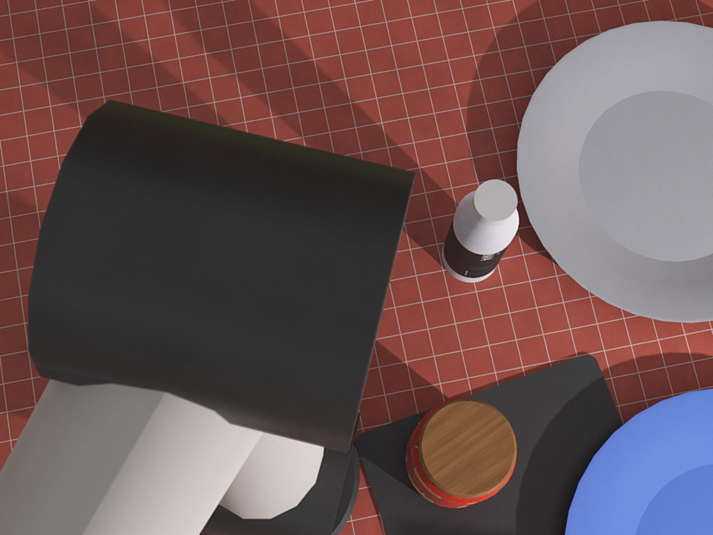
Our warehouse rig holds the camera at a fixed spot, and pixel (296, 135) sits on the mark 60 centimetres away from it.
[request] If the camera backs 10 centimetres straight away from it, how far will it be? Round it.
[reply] 70 centimetres
